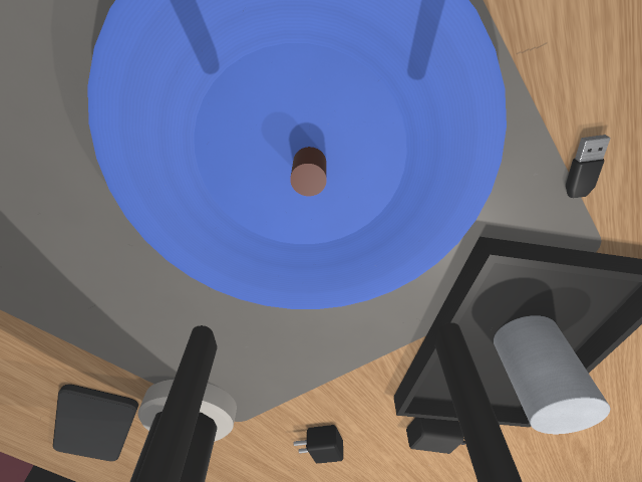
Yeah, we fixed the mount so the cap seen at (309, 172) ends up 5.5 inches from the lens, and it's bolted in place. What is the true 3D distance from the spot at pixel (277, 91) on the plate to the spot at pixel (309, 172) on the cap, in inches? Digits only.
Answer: 1.3
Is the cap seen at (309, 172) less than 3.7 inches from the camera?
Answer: no
